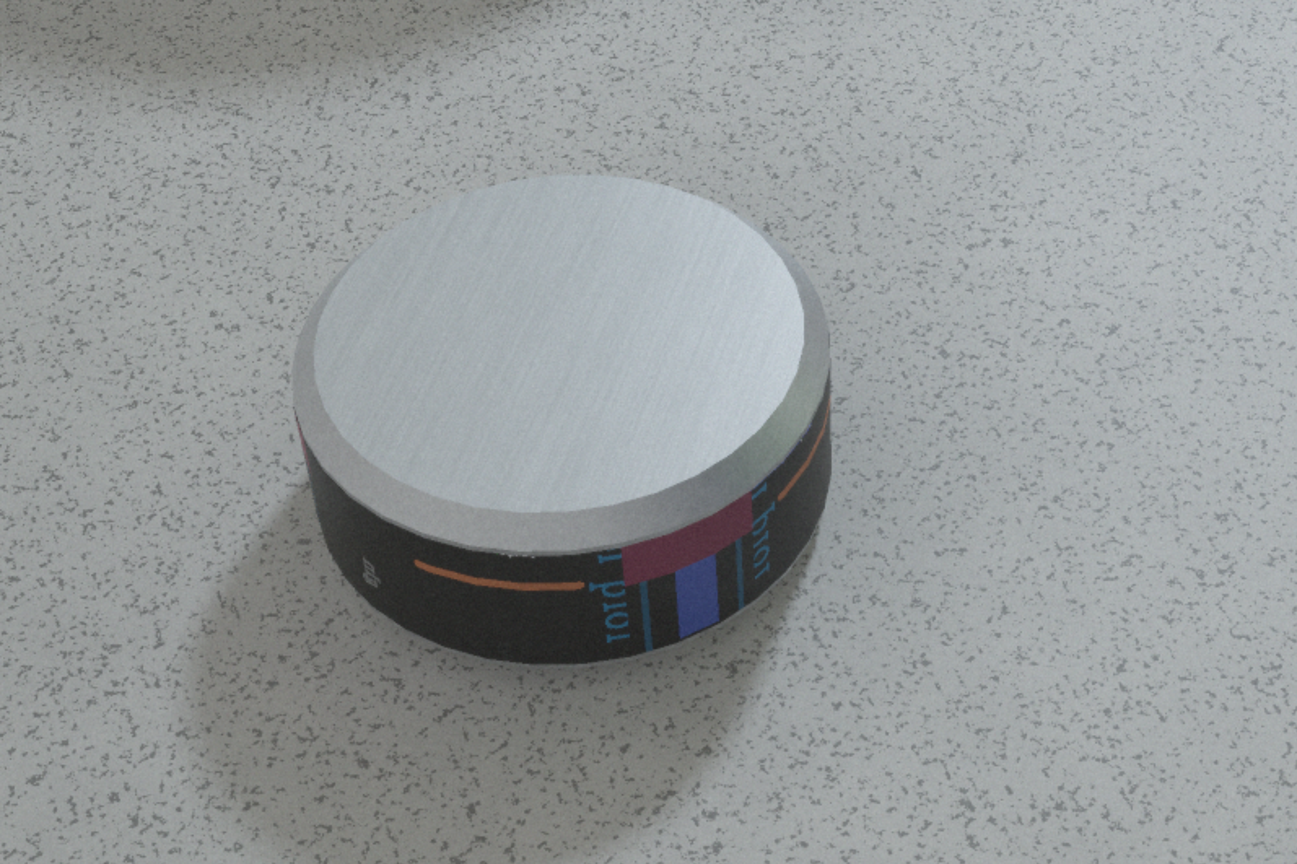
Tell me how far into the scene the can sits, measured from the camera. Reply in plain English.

Around 0.372 meters.

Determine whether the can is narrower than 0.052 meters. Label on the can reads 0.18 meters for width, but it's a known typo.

no

